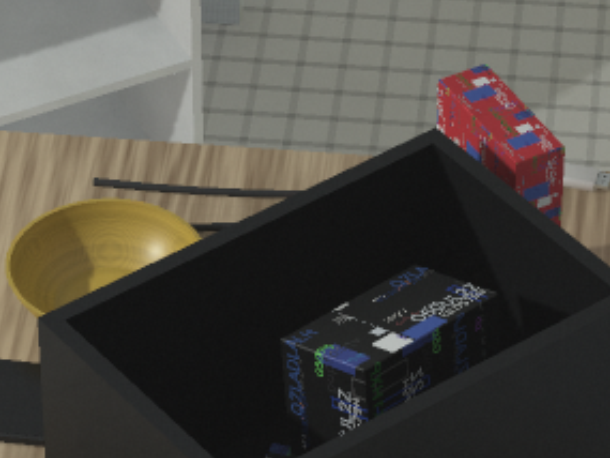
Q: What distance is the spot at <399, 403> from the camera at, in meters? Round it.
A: 2.4
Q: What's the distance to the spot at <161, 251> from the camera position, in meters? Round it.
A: 2.7
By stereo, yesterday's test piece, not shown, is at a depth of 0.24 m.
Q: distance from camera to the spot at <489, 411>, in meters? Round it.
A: 2.4
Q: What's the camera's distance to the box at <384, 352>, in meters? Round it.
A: 2.4
